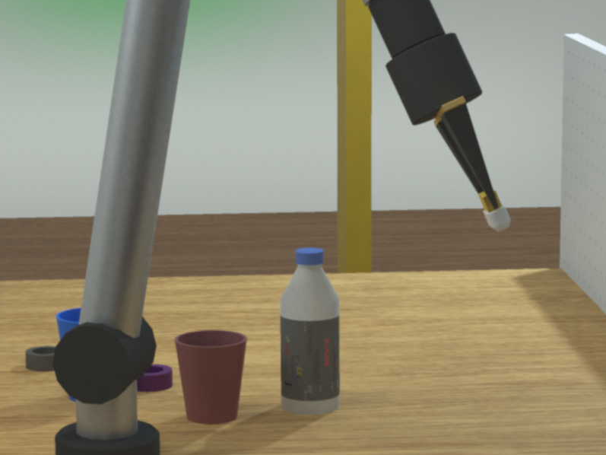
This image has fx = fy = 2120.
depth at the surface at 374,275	2.96 metres.
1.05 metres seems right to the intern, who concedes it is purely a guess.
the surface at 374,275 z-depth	2.96 metres.
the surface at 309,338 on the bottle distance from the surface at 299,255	0.09 metres.
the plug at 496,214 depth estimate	1.94 metres.
